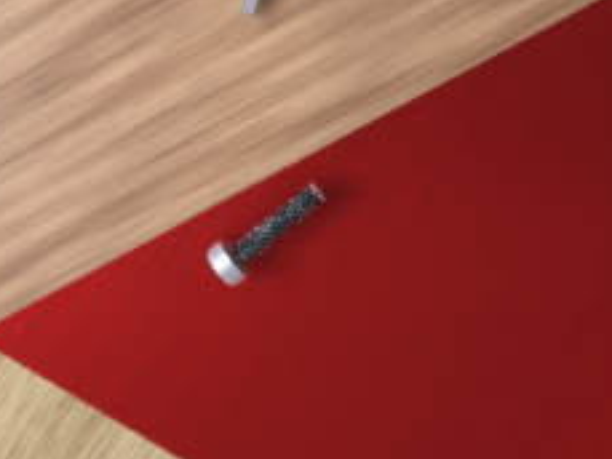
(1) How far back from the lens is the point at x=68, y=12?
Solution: Depth: 298 millimetres.
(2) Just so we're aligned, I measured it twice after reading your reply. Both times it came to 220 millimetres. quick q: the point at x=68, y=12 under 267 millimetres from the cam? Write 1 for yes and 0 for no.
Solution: 1
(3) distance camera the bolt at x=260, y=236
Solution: The depth is 234 millimetres.
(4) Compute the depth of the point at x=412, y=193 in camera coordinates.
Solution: 242 millimetres from the camera.
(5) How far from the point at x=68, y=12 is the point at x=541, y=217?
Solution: 157 millimetres
